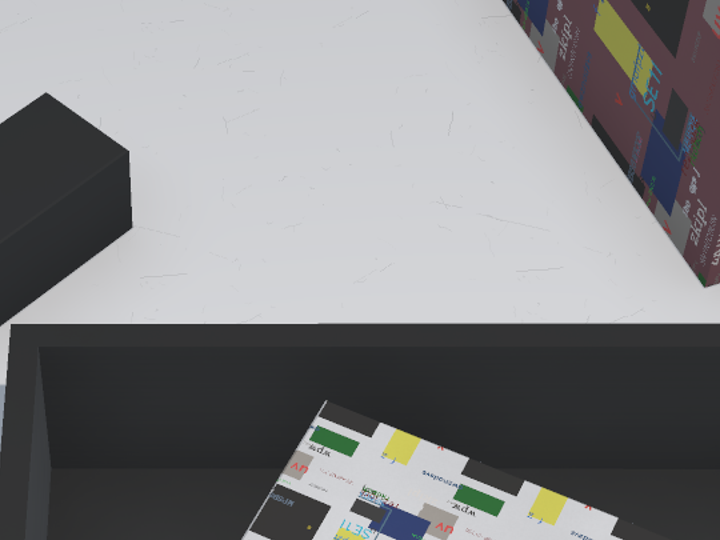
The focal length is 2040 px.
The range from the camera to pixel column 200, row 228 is 837 millimetres.
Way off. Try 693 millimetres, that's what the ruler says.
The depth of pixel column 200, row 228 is 693 millimetres.
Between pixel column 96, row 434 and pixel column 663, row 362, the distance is 167 millimetres.
